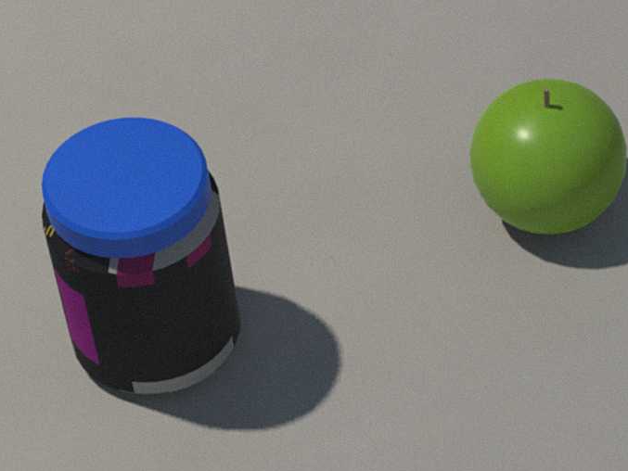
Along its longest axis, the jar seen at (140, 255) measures 11.7 cm.
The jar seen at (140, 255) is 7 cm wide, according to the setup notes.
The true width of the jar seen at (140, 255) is 7 cm.
